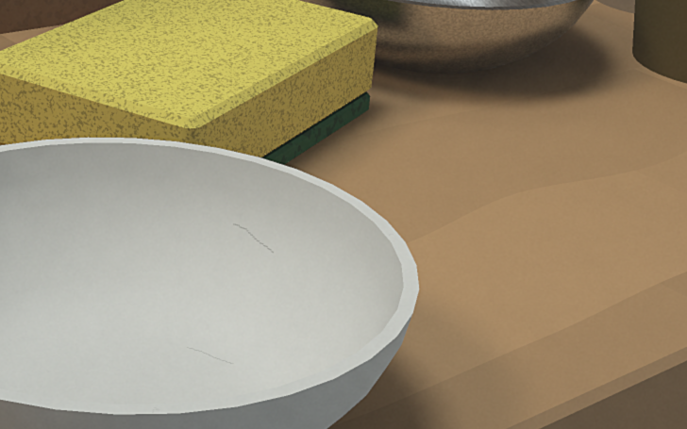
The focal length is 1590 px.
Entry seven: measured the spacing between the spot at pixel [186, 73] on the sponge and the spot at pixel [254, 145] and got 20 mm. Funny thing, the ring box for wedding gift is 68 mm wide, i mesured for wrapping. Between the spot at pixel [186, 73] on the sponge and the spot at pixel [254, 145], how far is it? 20 mm.
